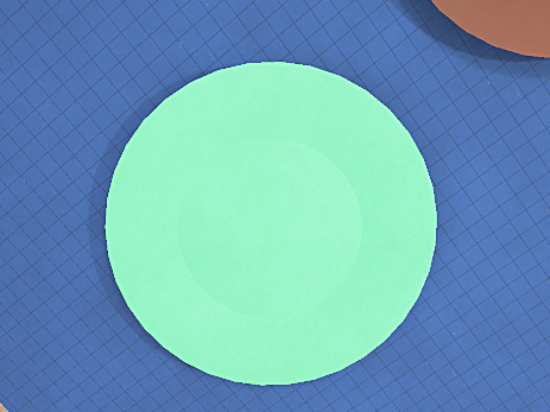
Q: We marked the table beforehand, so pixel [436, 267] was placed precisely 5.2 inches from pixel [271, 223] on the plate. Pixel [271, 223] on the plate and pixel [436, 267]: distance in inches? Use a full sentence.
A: The vector from pixel [271, 223] on the plate to pixel [436, 267] has a length of 5.2 inches.
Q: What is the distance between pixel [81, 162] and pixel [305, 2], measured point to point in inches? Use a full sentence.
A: As the crow flies, pixel [81, 162] to pixel [305, 2] is 7.8 inches.
